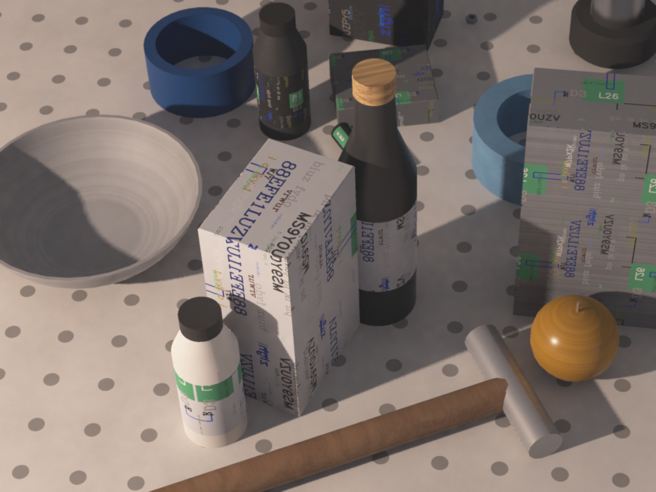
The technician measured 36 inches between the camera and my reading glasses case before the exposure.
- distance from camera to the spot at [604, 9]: 54.4 inches.
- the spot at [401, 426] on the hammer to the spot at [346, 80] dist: 14.9 inches.
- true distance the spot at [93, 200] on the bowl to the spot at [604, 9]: 18.9 inches.
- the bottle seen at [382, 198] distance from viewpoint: 43.6 inches.
